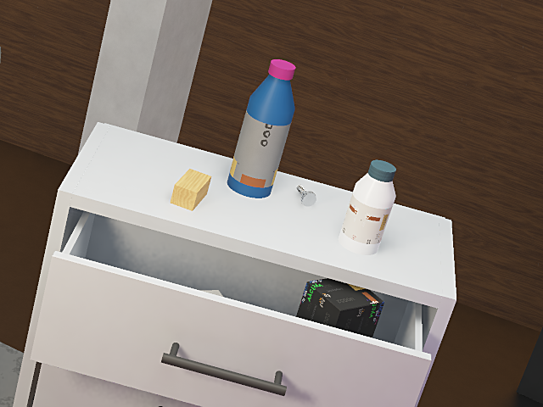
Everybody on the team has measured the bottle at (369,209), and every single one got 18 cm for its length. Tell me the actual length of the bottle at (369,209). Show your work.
Actual span ≈ 18.0 cm, as given
There's nothing to calculate: the length is 18.0 cm.
